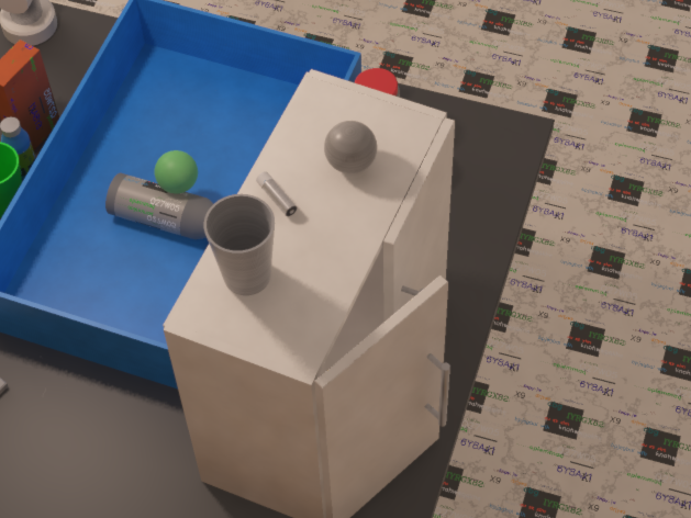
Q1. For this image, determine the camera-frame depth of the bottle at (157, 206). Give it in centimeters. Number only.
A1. 234

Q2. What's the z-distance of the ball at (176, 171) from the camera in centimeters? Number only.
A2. 231

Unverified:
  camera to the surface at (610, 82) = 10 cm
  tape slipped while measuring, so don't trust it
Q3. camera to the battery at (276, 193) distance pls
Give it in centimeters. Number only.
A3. 188

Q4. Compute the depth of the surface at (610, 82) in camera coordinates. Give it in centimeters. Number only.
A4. 360

